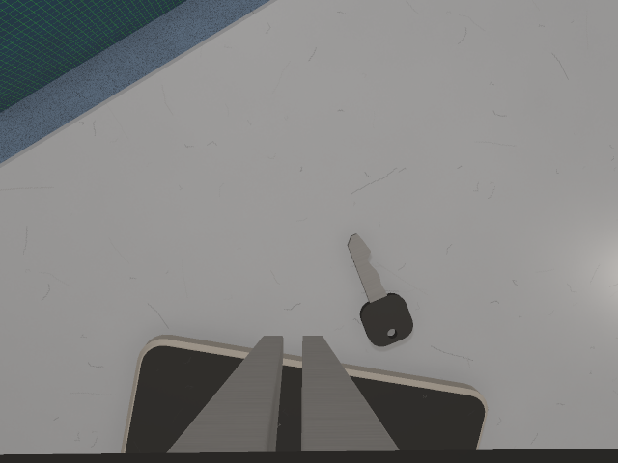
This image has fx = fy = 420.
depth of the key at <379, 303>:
7 inches.
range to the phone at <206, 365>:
6 inches.
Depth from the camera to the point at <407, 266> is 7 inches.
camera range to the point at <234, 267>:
7 inches.
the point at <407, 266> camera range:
7 inches.
